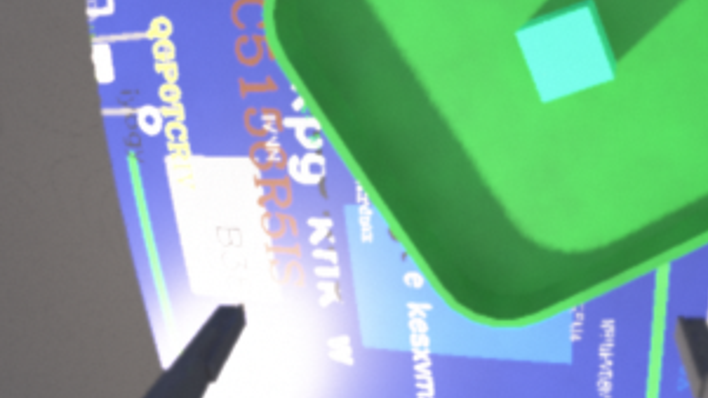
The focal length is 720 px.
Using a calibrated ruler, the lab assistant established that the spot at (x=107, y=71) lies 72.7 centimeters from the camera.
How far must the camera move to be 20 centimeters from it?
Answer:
That would be 52.7 centimeters.
